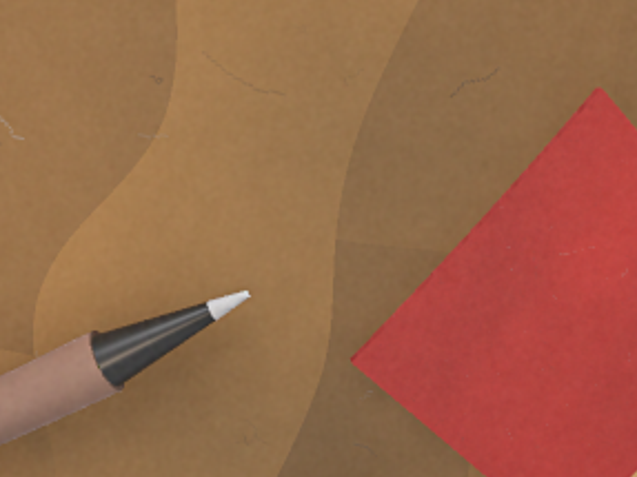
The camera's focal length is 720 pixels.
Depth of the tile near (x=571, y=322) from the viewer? roughly 17.9 centimeters
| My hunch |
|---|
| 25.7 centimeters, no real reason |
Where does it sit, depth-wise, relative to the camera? roughly 17.9 centimeters
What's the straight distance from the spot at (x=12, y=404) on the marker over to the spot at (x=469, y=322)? roughly 11.2 centimeters
